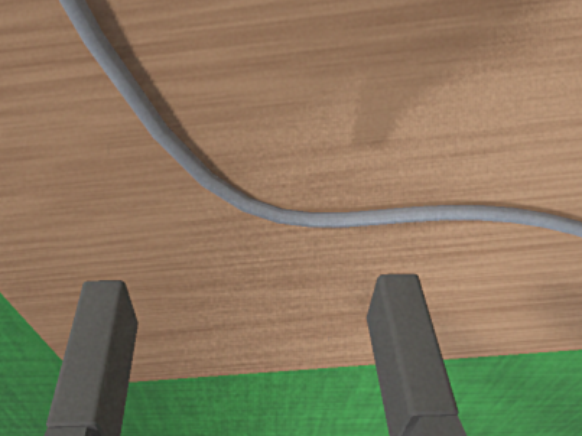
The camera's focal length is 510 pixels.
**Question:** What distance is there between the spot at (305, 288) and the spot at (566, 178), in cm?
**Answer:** 10.5 cm

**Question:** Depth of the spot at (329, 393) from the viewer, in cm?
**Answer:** 30.7 cm

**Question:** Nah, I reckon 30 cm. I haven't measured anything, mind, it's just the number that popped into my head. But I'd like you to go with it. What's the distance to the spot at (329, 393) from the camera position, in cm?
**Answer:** 30.7 cm

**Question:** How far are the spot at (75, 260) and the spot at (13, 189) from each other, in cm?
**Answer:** 4.1 cm

